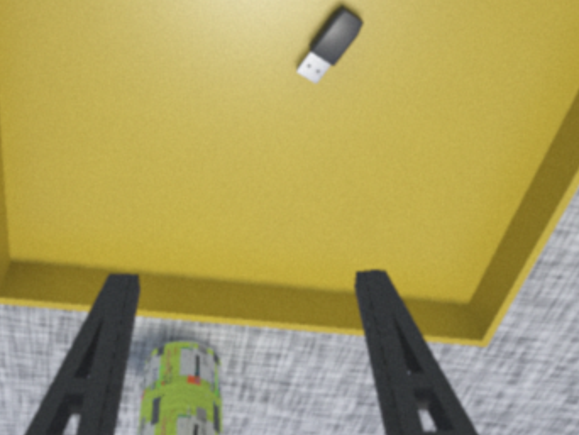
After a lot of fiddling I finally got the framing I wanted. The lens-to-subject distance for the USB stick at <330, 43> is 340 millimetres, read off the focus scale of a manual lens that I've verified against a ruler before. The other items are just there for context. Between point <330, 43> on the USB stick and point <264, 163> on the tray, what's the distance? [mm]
85

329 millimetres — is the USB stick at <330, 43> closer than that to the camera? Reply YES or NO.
NO

